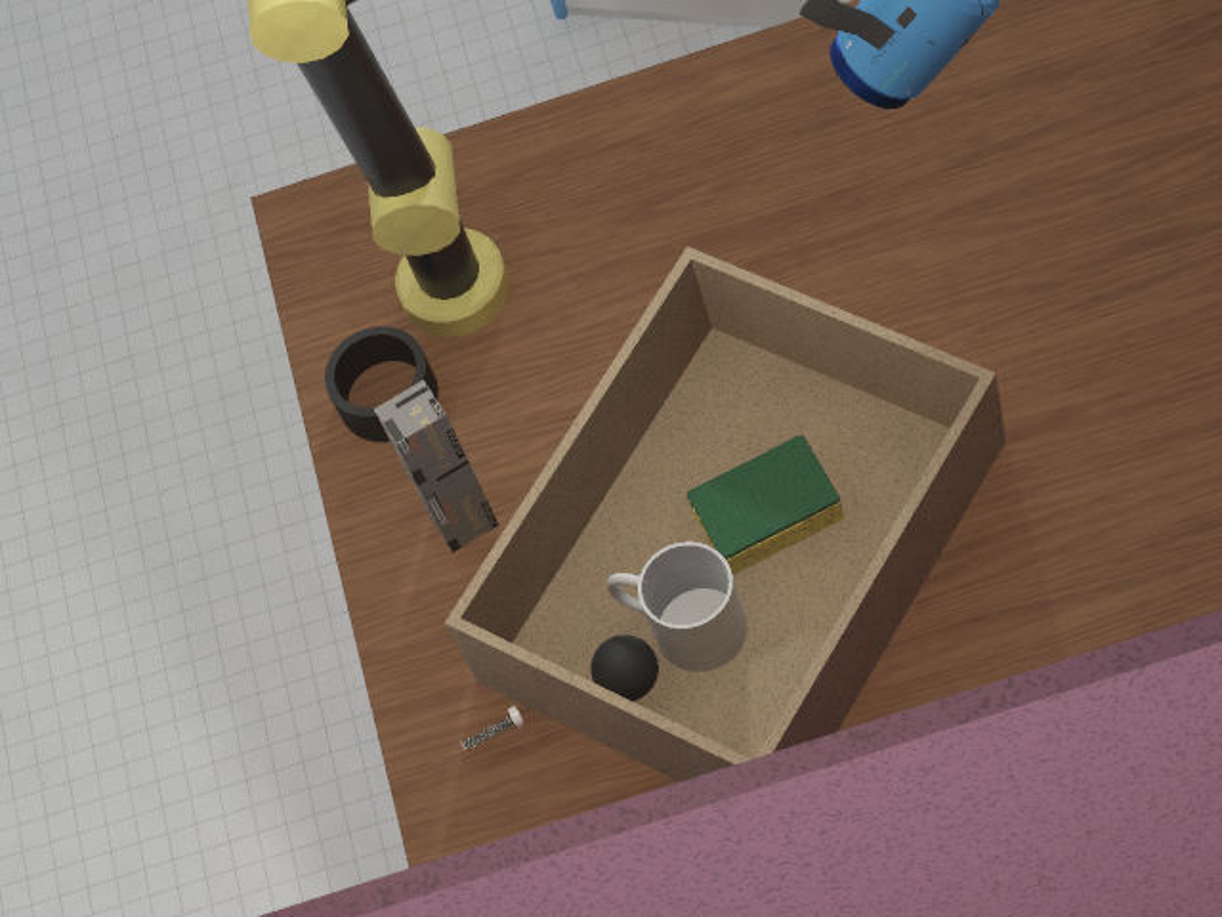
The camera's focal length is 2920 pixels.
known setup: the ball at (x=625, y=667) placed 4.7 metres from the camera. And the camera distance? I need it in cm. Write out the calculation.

Depth = 470.0 cm (as stated)
There's nothing to calculate: the depth is 470.0 cm.
